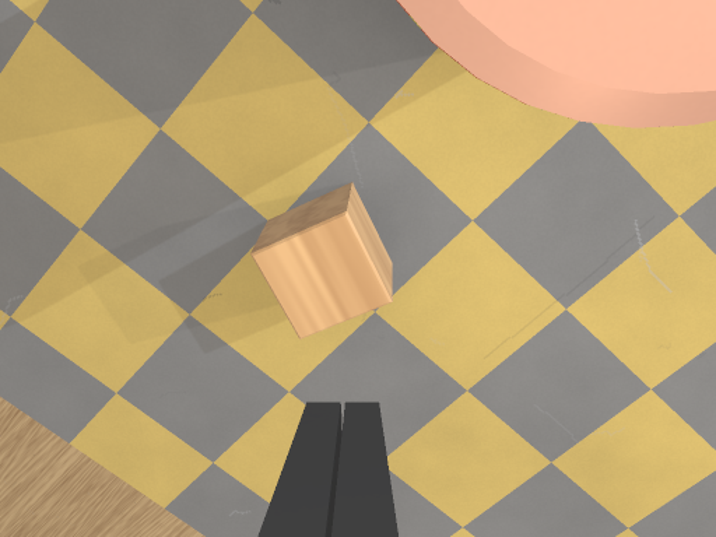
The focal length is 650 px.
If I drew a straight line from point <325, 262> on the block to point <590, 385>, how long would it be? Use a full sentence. Measured point to point, point <325, 262> on the block and point <590, 385> are 10.5 cm apart.
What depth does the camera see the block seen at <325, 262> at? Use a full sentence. Along the camera's viewing axis, the block seen at <325, 262> is 17.2 cm out.
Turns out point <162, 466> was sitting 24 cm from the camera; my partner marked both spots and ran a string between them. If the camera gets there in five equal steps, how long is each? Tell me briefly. It works out to 4.8 cm.
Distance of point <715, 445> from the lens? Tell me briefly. The range from the camera to point <715, 445> is 22.5 cm.
